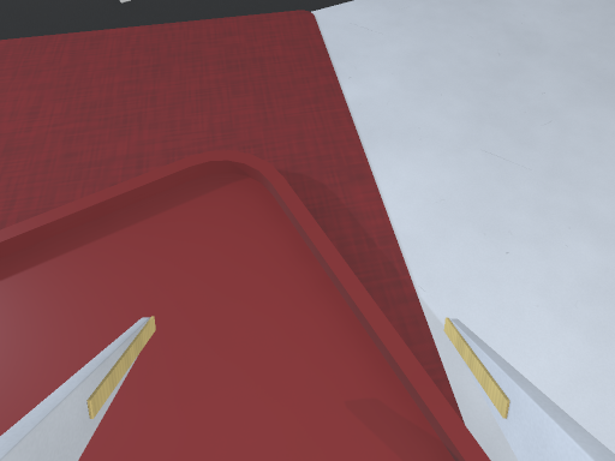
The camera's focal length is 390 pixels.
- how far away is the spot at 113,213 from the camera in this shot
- 208 mm
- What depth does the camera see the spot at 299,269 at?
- 189 mm
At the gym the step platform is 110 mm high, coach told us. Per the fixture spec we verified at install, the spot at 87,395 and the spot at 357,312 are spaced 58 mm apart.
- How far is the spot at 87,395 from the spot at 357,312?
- 58 mm
